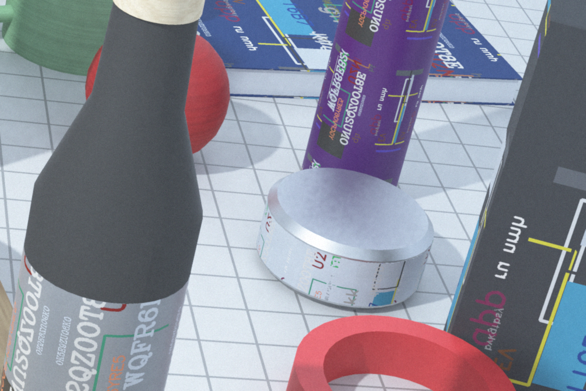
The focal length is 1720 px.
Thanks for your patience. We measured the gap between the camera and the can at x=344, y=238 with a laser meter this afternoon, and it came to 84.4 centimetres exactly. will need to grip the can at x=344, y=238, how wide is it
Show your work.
Distance from the camera ≈ 84.4 cm (as stated)
Endpoints: (262, 217), (426, 260)
Span in pixels = √((426 - 262)² + (260 - 217)²) = 170 px
Actual span = distance from the camera · span in pixels / focal length = 84.4 · 170 / 1720 = 8.3 cm
